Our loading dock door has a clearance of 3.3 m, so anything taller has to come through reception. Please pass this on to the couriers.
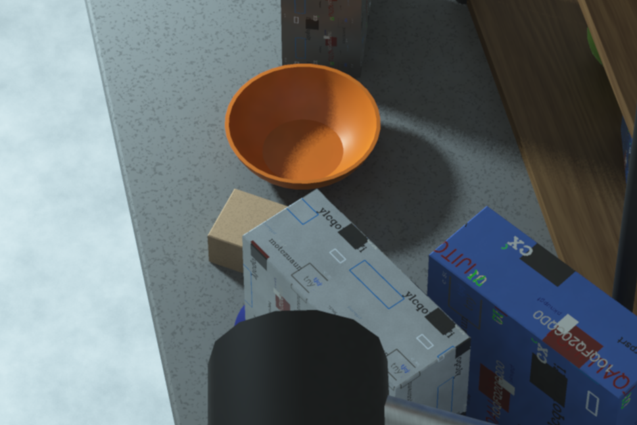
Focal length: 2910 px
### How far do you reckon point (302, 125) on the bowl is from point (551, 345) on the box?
0.44 m.

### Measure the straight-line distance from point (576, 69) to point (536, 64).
0.03 m.

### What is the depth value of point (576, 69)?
2.24 m.

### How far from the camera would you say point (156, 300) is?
2.12 m.

